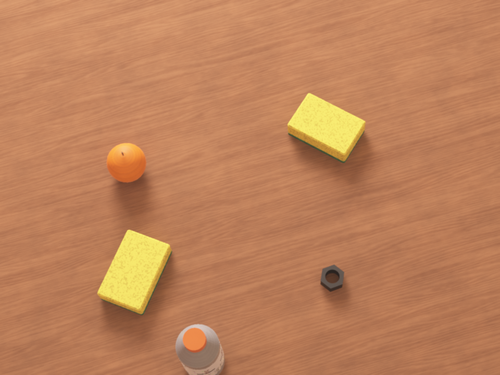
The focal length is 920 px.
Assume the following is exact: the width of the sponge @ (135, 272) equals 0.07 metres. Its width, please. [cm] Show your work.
True size = 7.0 cm (your figure)
So the width is 7.0 cm.
